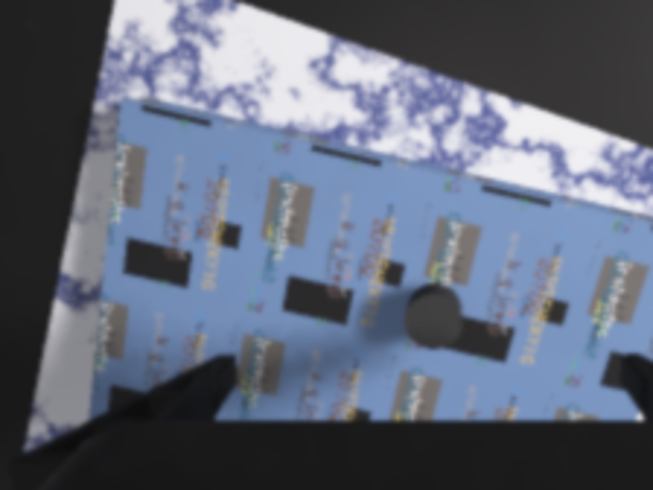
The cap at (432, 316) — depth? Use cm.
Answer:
About 18.6 centimeters.
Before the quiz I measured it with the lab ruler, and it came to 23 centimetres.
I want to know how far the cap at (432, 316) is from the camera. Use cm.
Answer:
23 centimeters.
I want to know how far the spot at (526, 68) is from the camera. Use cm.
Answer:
About 23.4 centimeters.
